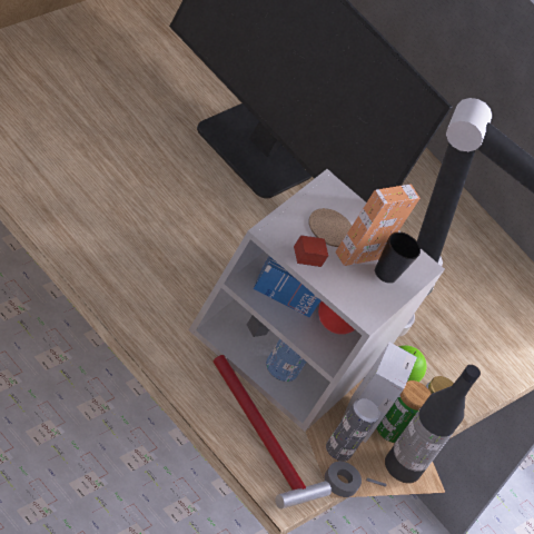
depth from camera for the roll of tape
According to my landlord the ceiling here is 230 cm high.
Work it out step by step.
True span ≈ 6.6 cm
Opposite edges: (330, 466), (355, 491)
Span in pixels = √((355 − 330)² + (491 − 466)²) = 35 px
Focal length ≈ 2530 px
Distance = focal length × true span / span in pixels = 2530 × 6.6 / 35 = 477.1 cm
